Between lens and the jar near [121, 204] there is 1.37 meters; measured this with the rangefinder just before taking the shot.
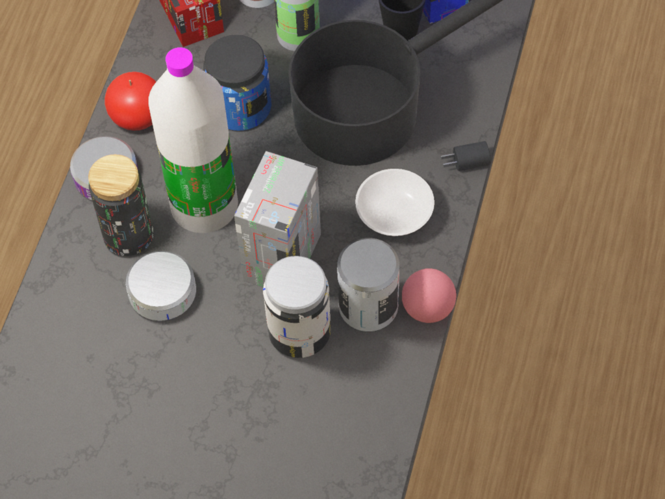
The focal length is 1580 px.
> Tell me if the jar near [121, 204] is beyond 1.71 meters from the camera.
No.
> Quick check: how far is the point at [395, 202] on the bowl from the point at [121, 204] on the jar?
0.26 meters.
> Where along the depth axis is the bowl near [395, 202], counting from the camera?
1.47 meters.
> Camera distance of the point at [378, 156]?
1.49 meters.
